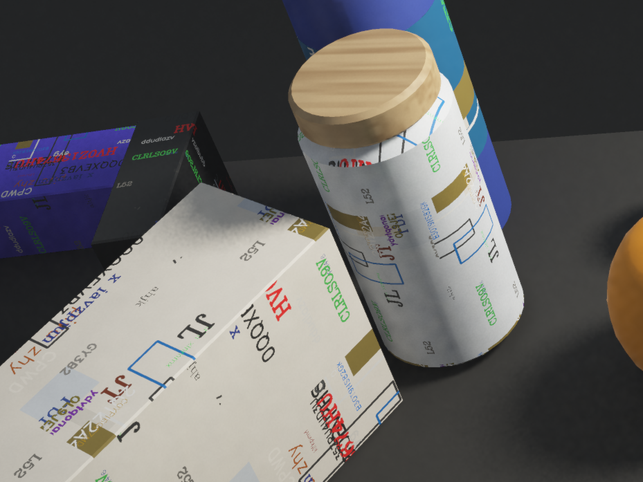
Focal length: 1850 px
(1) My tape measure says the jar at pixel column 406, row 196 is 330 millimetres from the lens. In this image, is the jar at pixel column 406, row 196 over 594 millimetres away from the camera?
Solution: No
